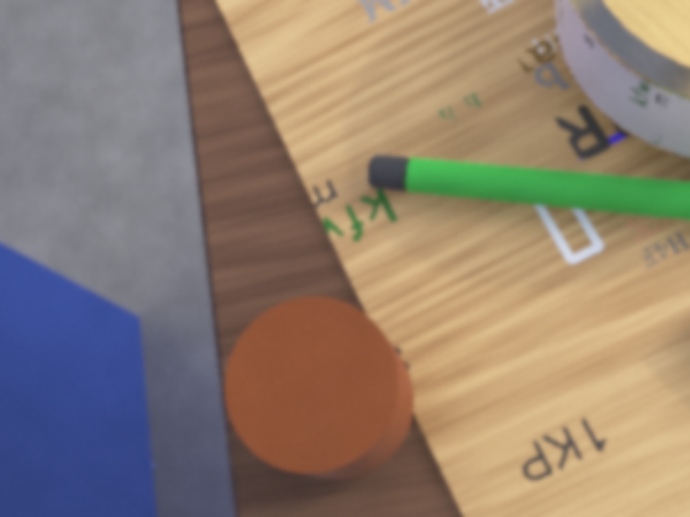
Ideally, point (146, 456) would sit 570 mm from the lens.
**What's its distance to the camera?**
899 mm.

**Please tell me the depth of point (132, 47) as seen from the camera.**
1074 mm.

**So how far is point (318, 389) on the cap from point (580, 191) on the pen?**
75 mm.

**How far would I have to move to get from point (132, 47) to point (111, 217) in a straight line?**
228 mm.

